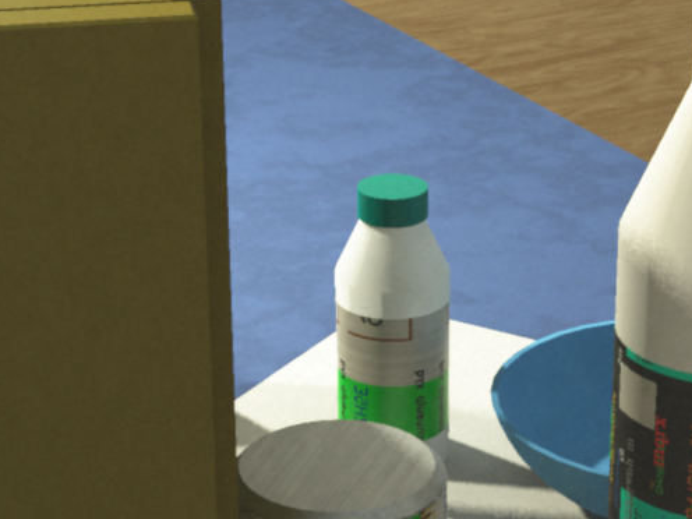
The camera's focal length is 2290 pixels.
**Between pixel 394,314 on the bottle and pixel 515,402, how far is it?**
Roughly 6.9 cm

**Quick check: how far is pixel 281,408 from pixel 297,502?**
Roughly 31 cm

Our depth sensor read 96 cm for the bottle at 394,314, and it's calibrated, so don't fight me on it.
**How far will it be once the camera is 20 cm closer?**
76 cm

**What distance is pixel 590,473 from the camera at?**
Roughly 89.8 cm

